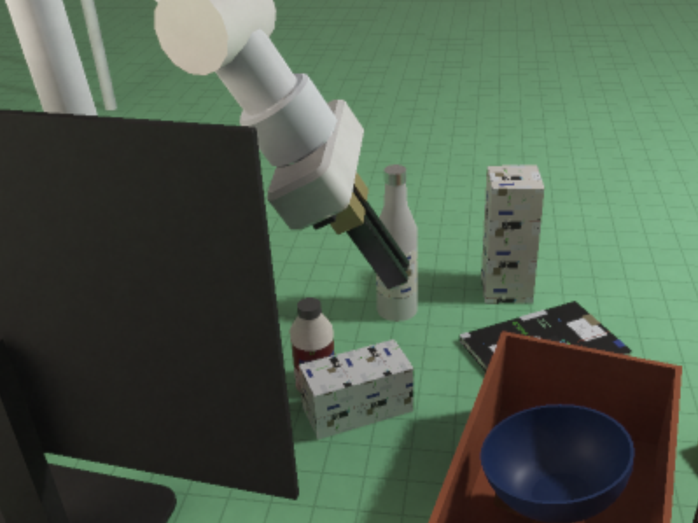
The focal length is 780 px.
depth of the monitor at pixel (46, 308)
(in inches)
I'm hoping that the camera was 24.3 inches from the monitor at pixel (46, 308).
25.9
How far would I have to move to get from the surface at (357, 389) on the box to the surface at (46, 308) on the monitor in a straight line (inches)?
15.7
